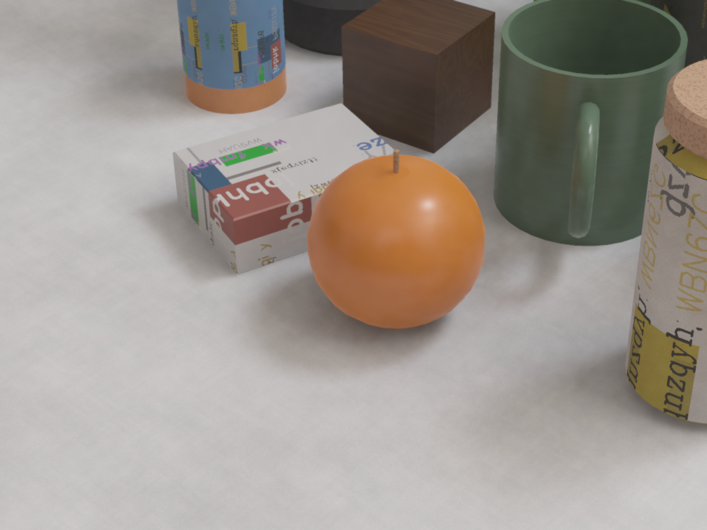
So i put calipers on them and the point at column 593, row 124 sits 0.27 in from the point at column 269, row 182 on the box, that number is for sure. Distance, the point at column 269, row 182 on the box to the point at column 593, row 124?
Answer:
Roughly 6 in. The 0.27 in figure must have the wrong number or unit.
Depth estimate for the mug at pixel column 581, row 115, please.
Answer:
roughly 24 in
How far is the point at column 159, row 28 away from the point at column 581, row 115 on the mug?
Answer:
roughly 13 in
